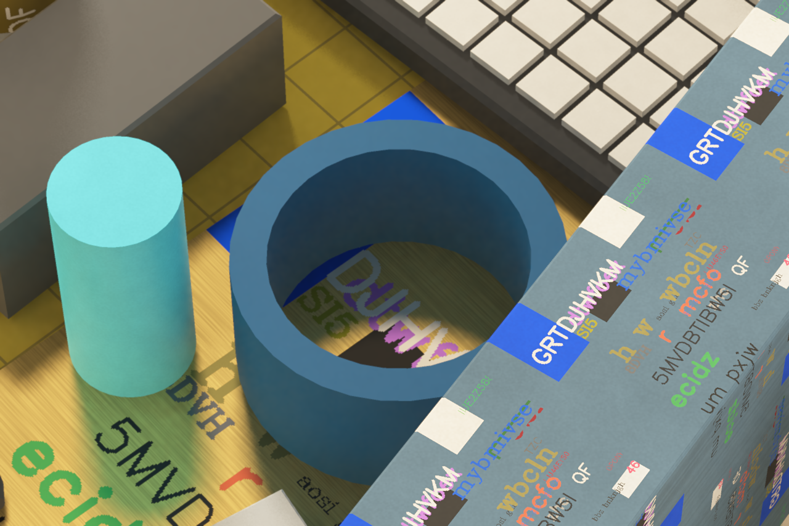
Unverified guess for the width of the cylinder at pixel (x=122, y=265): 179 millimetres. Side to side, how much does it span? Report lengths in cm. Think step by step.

Distance ≈ 103.6 cm
Edges: (57, 273), (188, 260)
Size in pixels = √((188 − 57)² + (273 − 260)²) = 132 px
Focal length ≈ 3640 px
Physical size = distance × size in pixels ÷ focal length = 103.6 × 132 ÷ 3640 = 3.8 cm
